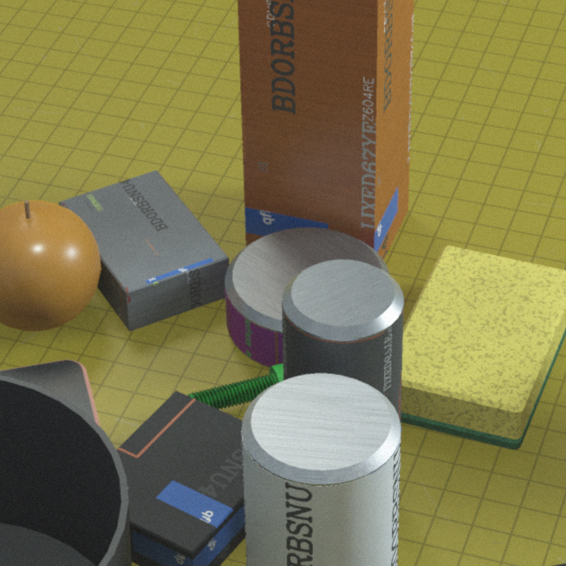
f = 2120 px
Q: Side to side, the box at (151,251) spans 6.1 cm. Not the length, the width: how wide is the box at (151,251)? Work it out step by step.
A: Actual size ≈ 6.1 cm (your figure)
No estimate is needed, so the answer is 6.1 cm.
